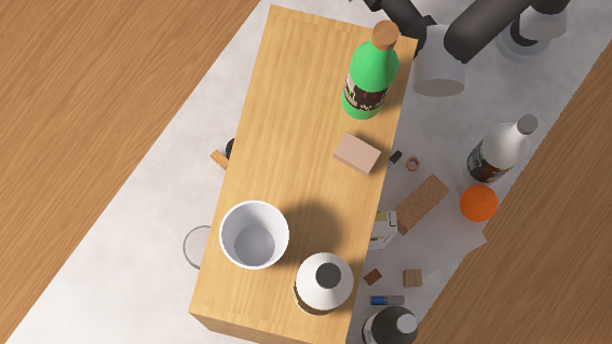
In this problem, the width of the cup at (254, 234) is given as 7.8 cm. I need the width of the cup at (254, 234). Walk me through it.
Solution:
True size = 7.8 cm (your figure)
So the width is 7.8 cm.
